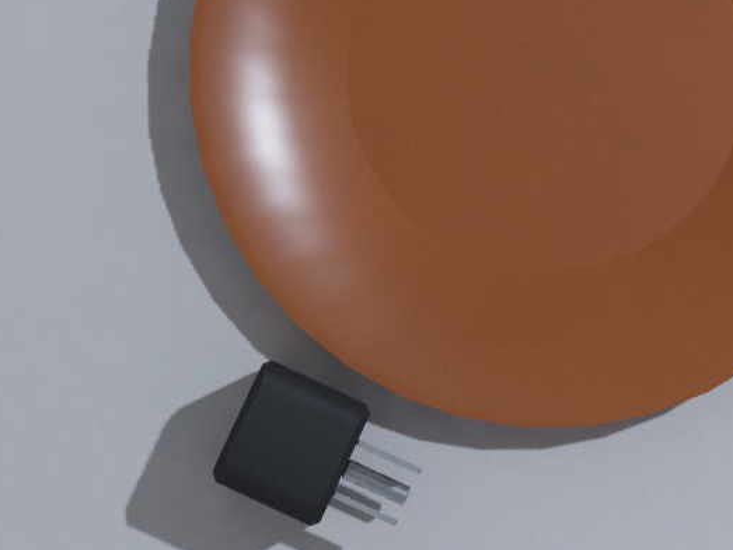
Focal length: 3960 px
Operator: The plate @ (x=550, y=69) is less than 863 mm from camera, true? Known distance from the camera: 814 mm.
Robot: Yes.
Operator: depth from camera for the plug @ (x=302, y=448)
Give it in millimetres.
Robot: 781 mm.
